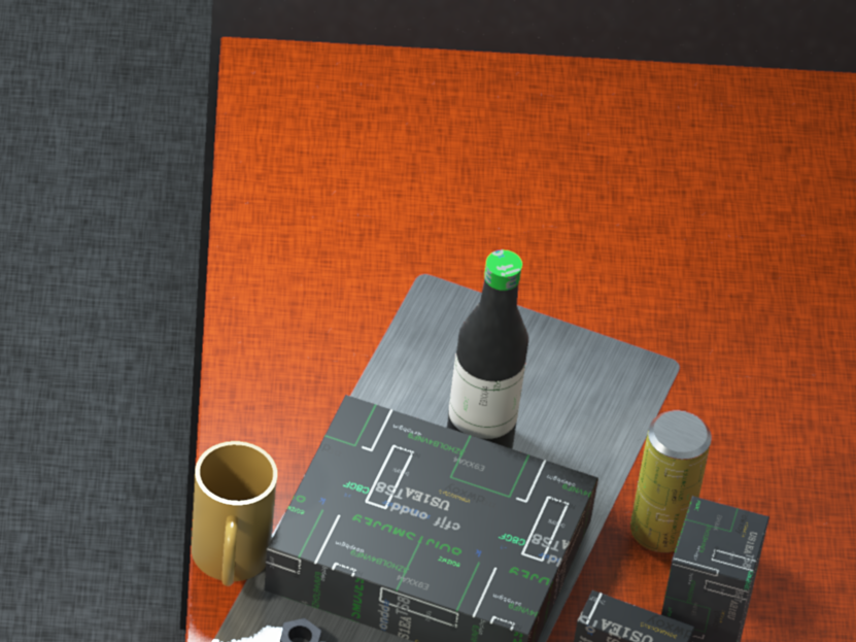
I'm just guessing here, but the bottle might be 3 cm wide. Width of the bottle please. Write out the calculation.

Distance from the camera ≈ 330.6 cm
Edges: (457, 342), (526, 352)
Size in the image = √((526 − 457)² + (352 − 342)²) = 70 px
Focal length ≈ 3900 px
True size = distance from the camera × size in the image / focal length = 330.6 × 70 / 3900 = 5.9 cm
